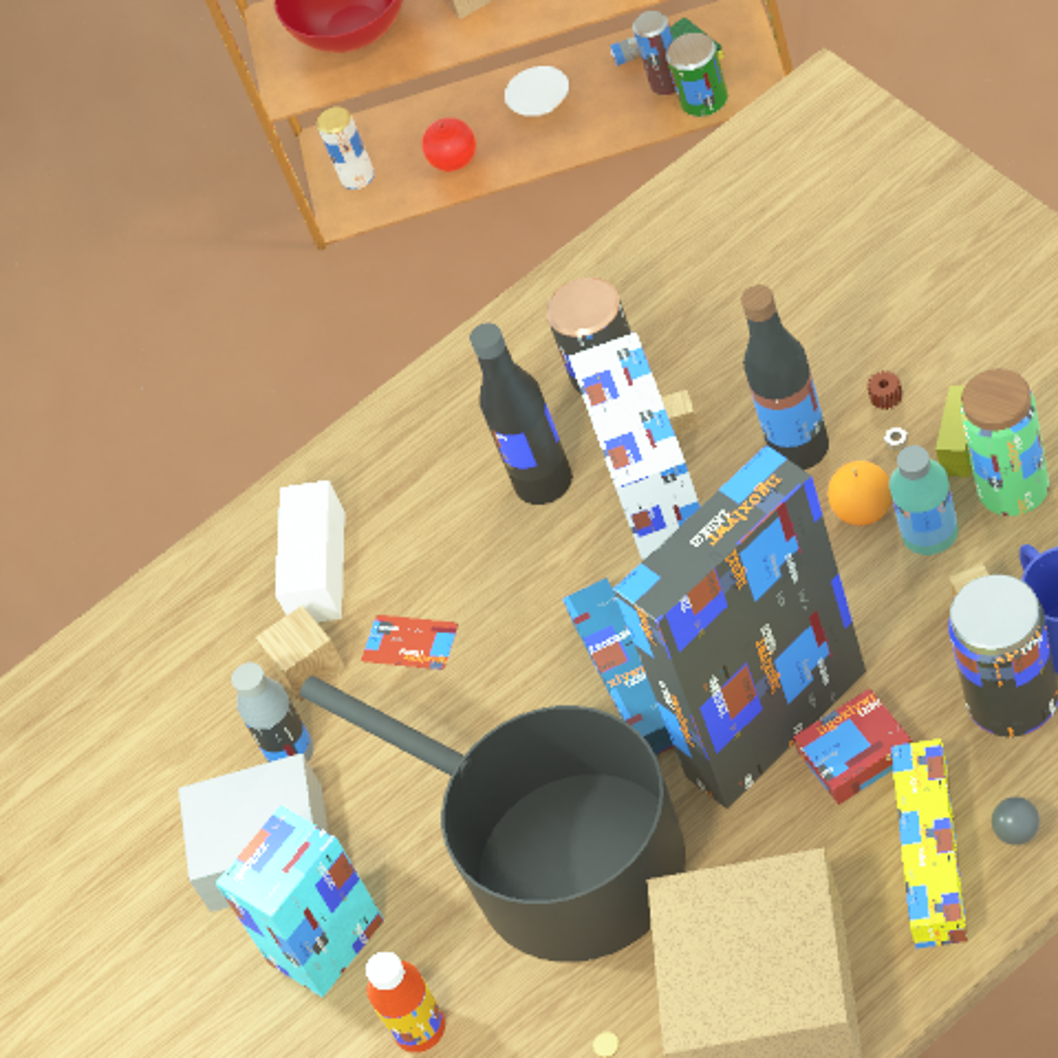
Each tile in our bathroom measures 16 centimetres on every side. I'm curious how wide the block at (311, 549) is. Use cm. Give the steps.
Distance: about 300.7 cm
Edge pixels: (278, 551), (342, 551)
Apparent size = 342 - 278 = 64 px
Focal length: about 3090 px
Physical size = distance * apparent size / focal length = 300.7 * 64 / 3090 = 6.2 cm
